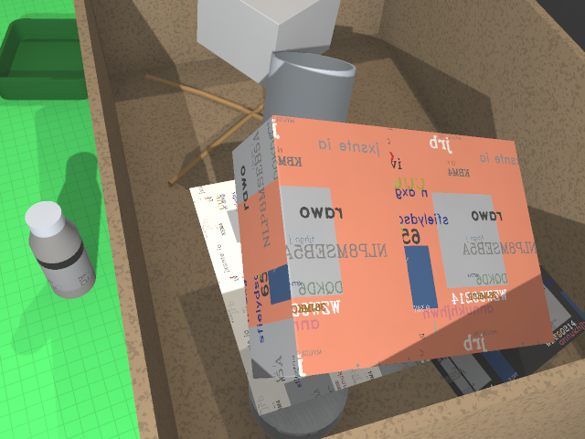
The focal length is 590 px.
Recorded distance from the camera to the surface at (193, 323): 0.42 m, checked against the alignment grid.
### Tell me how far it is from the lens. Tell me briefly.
0.42 m.

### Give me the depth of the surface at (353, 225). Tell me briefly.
0.274 m.

